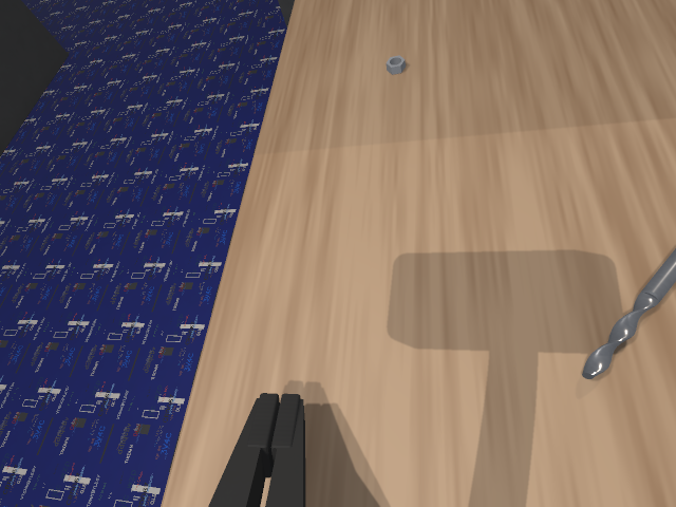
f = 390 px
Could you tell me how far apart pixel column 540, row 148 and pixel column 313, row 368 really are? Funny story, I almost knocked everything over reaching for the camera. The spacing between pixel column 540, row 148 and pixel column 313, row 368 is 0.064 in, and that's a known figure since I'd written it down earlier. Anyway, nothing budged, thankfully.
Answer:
It looks closer to 5.6 in, so I'd double-check that 0.064 in.
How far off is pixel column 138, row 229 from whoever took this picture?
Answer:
50.5 in.
